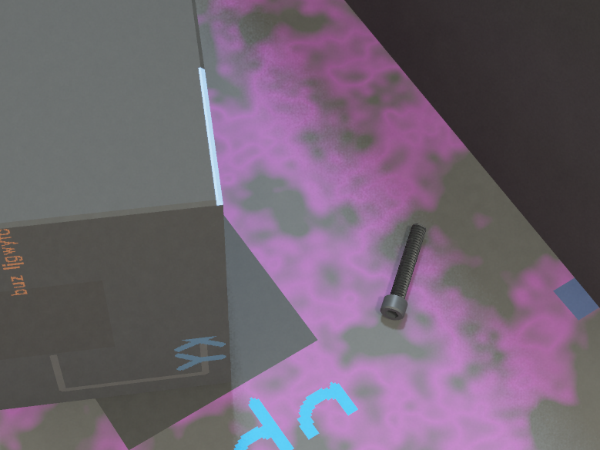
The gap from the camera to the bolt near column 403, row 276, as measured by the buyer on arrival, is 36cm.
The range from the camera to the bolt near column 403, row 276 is 36cm.
